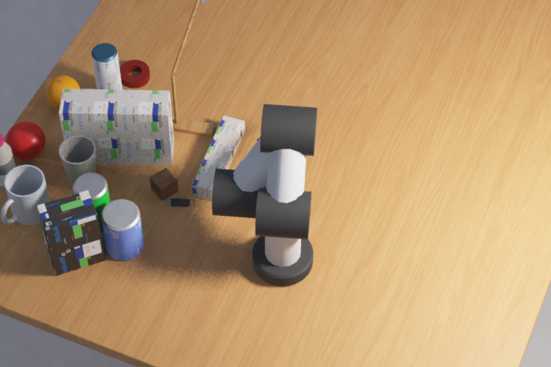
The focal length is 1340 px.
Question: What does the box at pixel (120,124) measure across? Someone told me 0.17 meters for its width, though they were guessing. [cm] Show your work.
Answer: Distance from the camera: about 265.7 cm
Endpoints: (61, 125), (172, 128)
Apparent size = sqrt((172 - 61)^2 + (128 - 125)^2) = 111 px
True size = distance from the camera * apparent size / focal length = 265.7 * 111 / 1340 = 22.0 cm
